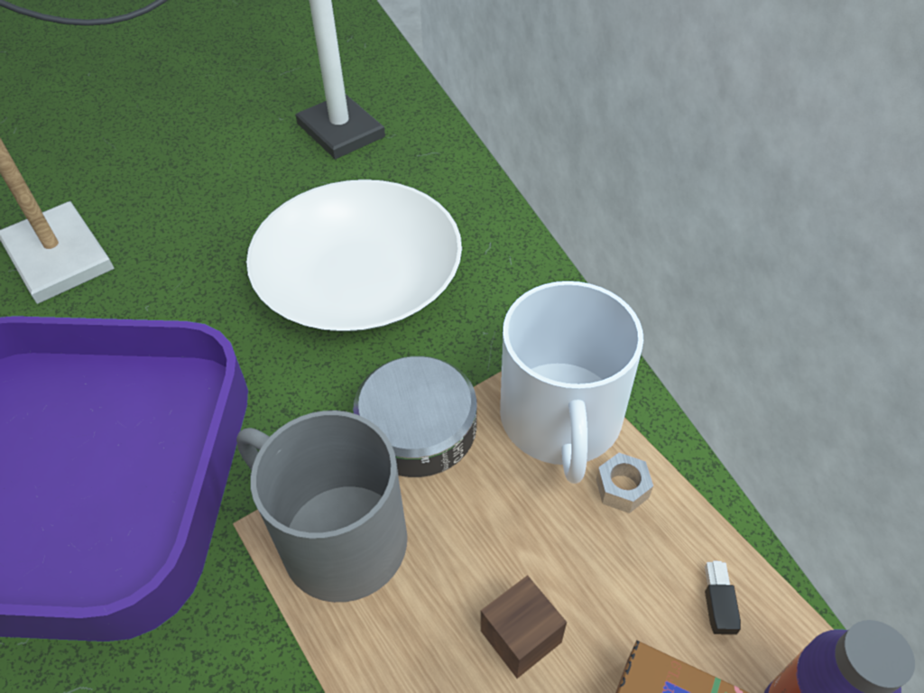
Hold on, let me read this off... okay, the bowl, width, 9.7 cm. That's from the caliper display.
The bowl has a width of 9.7 cm.
